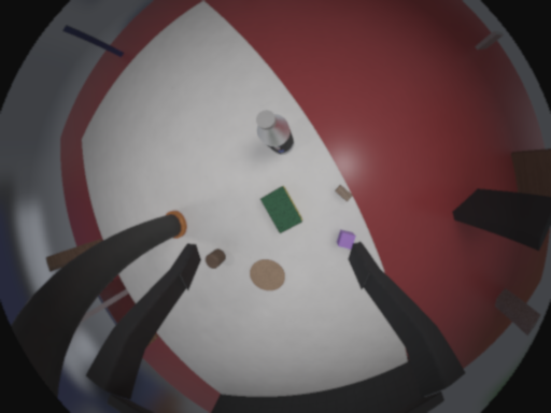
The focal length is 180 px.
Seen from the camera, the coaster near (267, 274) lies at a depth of 475mm.
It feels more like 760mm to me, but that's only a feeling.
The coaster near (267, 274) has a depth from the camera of 475mm.
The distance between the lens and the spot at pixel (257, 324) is 512mm.
